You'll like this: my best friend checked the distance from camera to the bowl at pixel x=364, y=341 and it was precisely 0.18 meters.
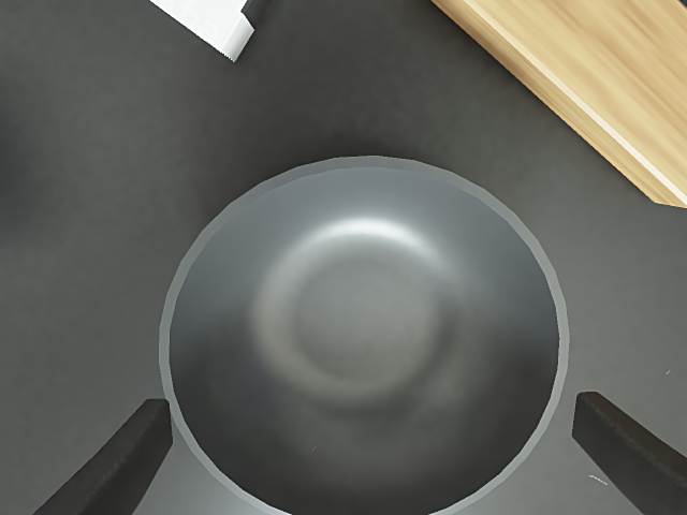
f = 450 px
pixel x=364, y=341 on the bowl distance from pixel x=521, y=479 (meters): 0.099
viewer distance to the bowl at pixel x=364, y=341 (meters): 0.18
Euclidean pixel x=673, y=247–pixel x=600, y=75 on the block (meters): 0.08
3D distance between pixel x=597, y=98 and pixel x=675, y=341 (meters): 0.111
